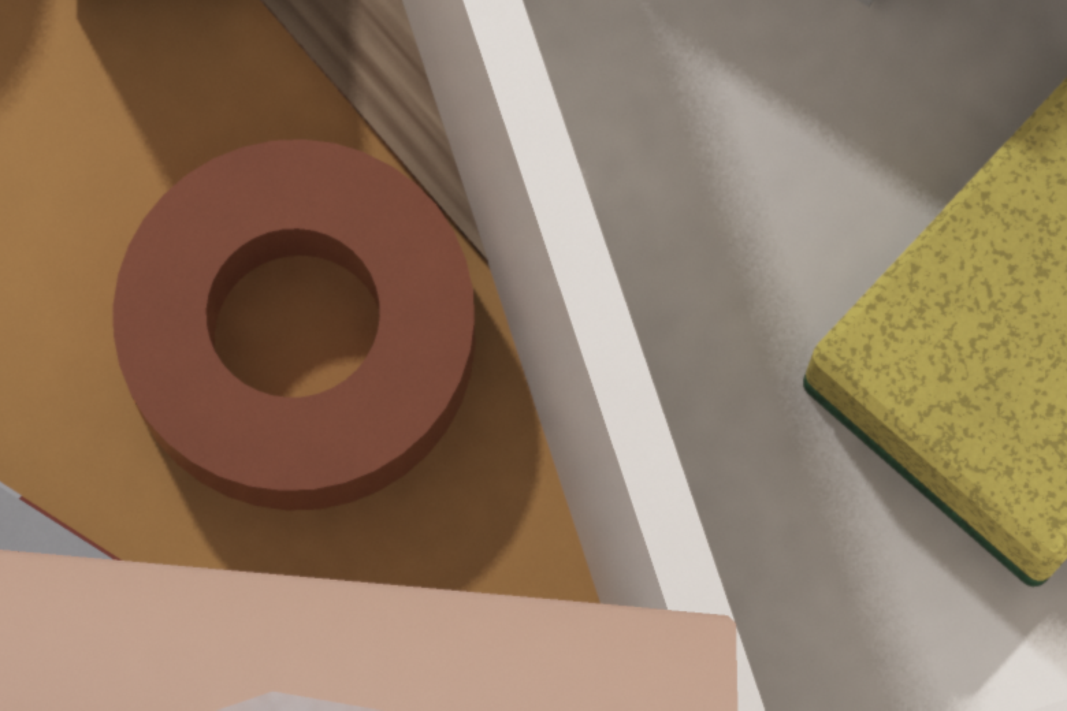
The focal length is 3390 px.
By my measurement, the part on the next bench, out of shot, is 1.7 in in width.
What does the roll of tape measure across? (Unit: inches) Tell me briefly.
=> Somewhere near 2.6 in.
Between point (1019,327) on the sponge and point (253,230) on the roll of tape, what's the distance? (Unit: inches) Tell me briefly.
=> The distance is about 5.5 in.
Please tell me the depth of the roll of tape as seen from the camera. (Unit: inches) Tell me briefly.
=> Looks like 24.7 in.
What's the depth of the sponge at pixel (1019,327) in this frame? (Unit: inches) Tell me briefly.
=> Estimated at 23.7 in.
